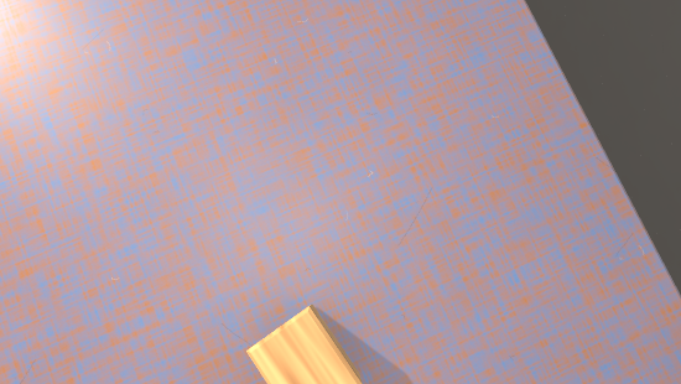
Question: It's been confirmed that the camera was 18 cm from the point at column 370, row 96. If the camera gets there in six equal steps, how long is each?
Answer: That comes to 3 cm.

